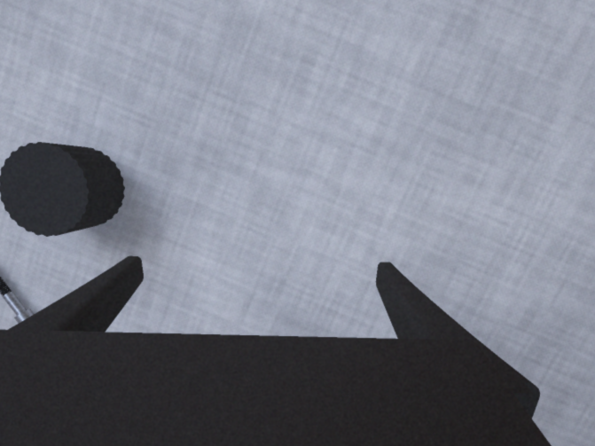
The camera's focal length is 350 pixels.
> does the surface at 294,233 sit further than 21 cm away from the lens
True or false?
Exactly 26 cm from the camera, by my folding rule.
True.
